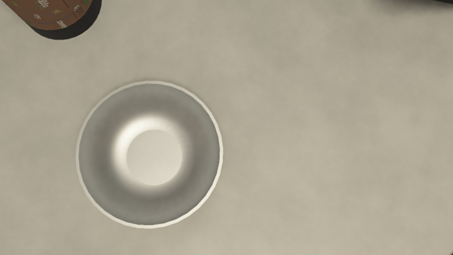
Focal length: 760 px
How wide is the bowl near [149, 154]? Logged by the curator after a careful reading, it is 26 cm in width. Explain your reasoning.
True size = 26.0 cm (given)
So the width is 26.0 cm.
